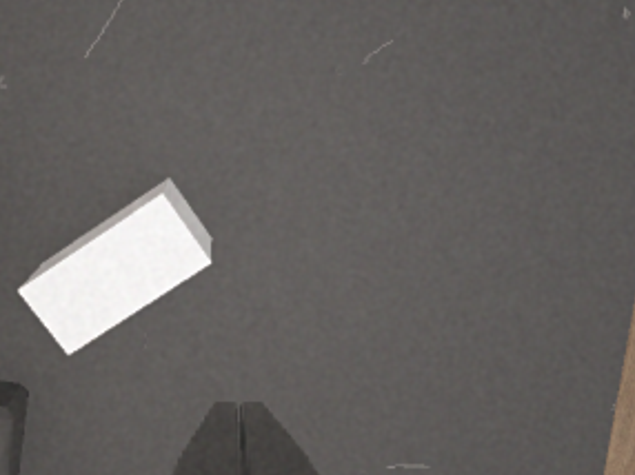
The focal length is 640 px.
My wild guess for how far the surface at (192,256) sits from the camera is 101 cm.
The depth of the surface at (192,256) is 18 cm.
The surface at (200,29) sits 19 cm from the camera.
